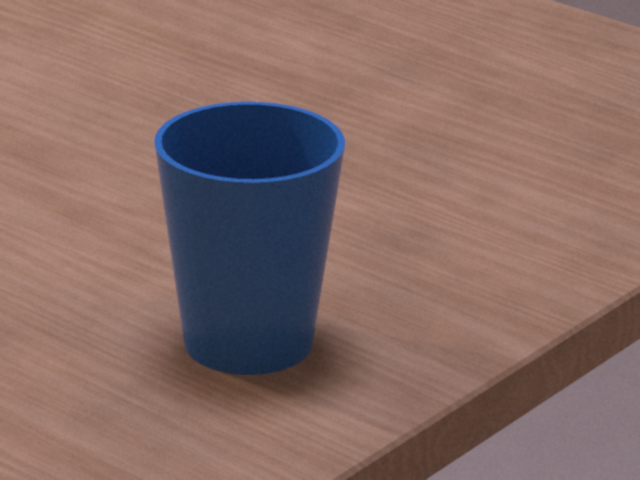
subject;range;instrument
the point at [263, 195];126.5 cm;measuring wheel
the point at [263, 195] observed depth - 126.5 cm
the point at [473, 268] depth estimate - 143.6 cm
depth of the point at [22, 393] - 130.6 cm
